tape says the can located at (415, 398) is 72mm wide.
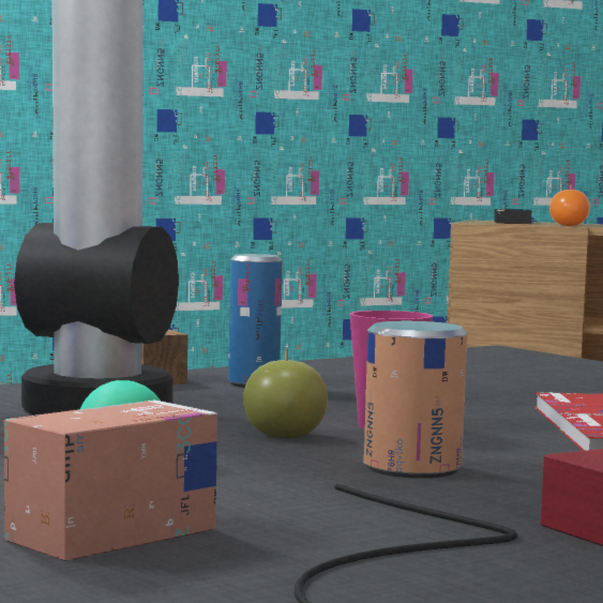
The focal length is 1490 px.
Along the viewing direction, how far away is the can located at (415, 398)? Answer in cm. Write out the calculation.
Physical size = 7.2 cm (your figure)
Edge pixels: (366, 398), (464, 401)
Size in pixels = √((464 - 366)² + (401 - 398)²) = 98 px
Distance from the camera = focal length × physical size / size in pixels = 1490 × 7.2 / 98 = 109.5 cm
